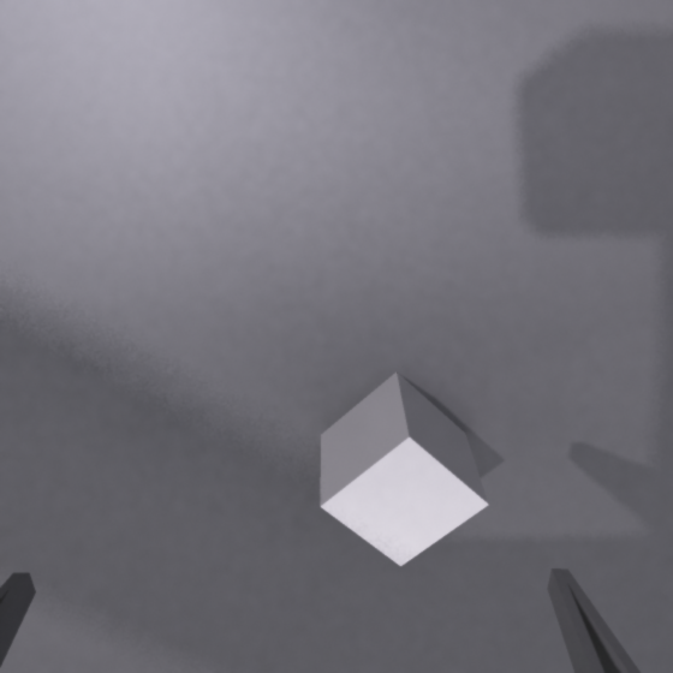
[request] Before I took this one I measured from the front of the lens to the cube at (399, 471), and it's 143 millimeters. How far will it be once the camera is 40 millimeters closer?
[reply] 103 millimeters.
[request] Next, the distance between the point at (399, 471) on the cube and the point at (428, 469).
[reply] 6 millimeters.
